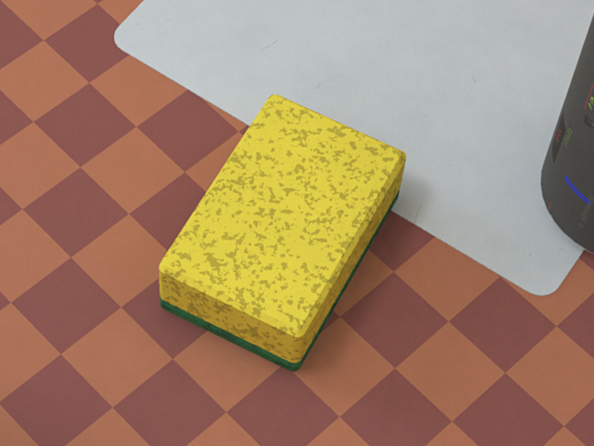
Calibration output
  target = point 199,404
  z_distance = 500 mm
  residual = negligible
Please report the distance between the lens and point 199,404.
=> 500 mm
